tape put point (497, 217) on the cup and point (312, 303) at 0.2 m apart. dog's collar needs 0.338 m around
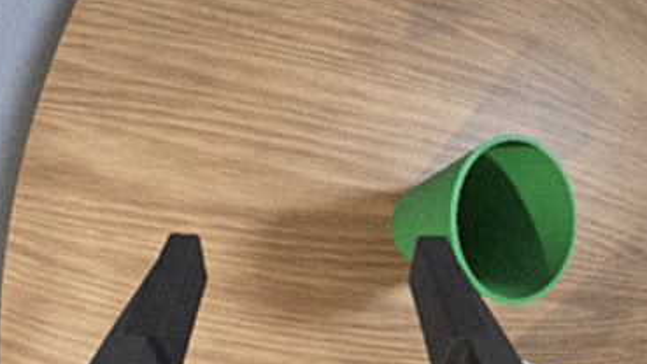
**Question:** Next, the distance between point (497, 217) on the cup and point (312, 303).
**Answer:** 0.2 m

